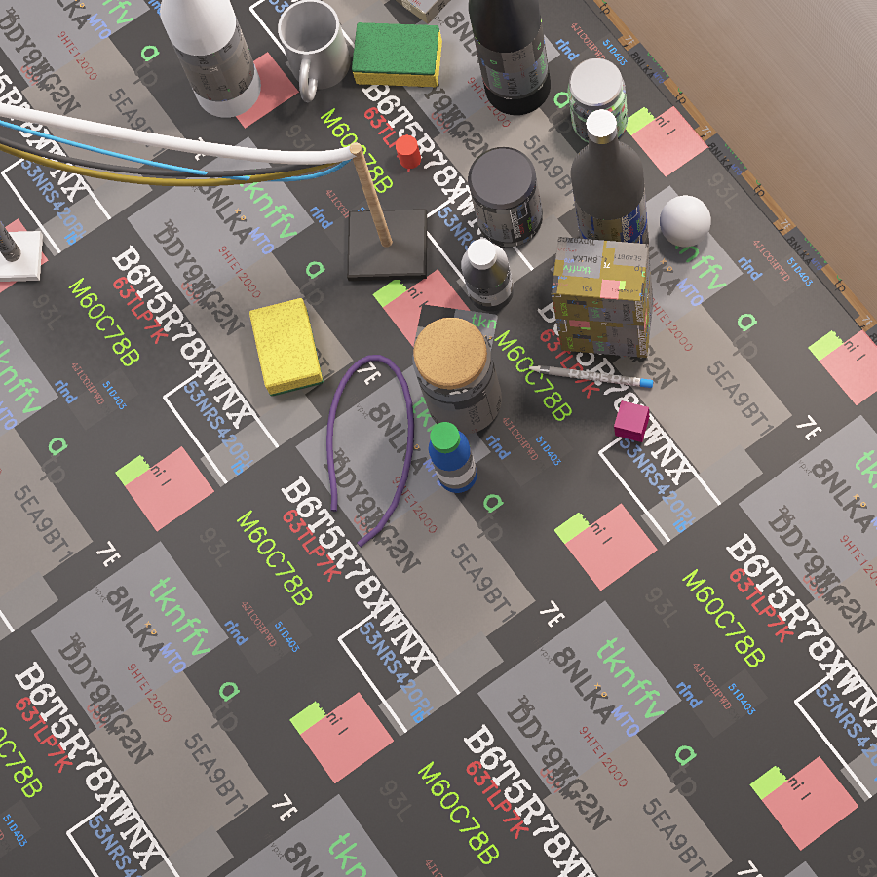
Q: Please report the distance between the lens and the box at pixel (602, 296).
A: 2.52 metres
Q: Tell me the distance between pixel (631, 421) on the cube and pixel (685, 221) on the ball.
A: 0.23 metres
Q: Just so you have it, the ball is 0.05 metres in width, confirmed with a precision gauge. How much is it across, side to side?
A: 0.05 metres
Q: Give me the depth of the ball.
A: 2.44 metres
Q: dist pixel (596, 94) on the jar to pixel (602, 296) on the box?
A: 0.25 metres
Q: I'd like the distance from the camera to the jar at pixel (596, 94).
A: 2.45 metres
